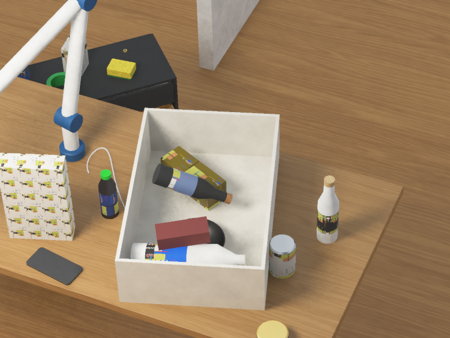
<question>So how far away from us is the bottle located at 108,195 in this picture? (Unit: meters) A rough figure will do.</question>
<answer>4.1 meters</answer>
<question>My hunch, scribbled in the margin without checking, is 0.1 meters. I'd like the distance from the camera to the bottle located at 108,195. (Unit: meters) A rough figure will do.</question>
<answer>4.1 meters</answer>
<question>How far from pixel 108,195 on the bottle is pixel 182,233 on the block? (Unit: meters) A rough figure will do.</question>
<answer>0.3 meters</answer>
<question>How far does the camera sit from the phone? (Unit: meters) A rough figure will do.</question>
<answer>4 meters</answer>
